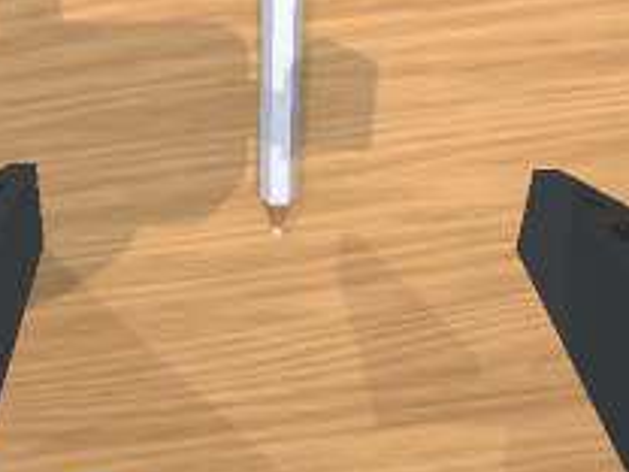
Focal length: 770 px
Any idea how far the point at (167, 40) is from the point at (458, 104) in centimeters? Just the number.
8.6
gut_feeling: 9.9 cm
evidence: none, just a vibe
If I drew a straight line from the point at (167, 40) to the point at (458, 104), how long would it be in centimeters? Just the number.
8.6
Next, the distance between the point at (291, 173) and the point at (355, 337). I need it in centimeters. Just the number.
7.3
